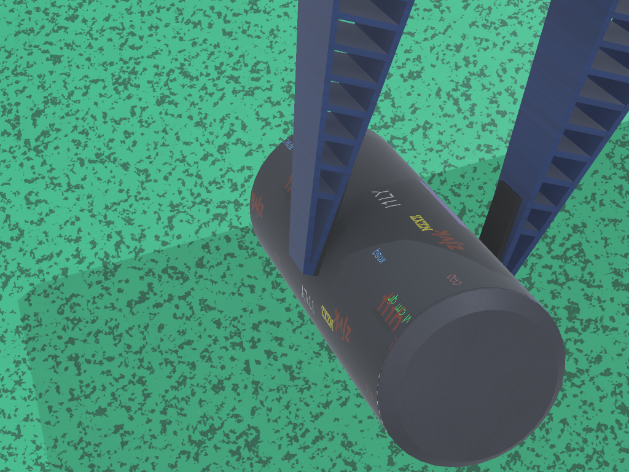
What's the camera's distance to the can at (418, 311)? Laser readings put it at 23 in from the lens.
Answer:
According to the information above, 23 in.
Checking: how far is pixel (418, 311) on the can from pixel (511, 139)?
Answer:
5 in
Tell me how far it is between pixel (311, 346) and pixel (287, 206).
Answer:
It comes to 56 in.
